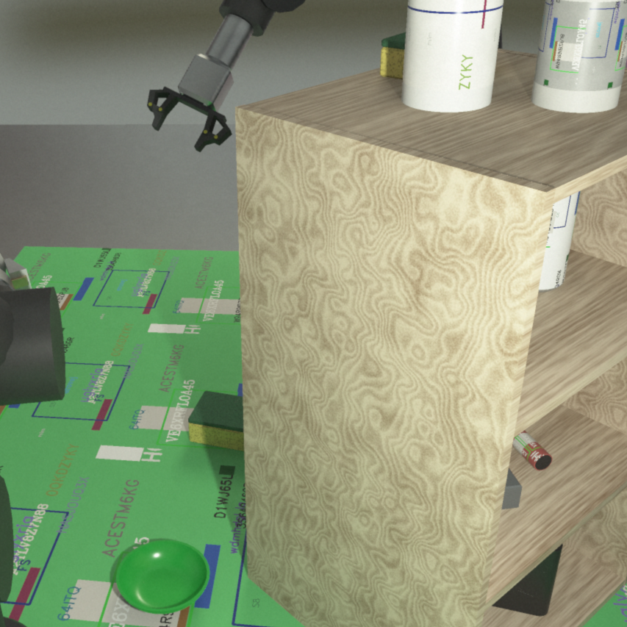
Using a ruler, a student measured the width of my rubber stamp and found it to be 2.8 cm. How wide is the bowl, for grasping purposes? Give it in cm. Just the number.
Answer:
9.7
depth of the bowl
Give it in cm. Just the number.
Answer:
88.7
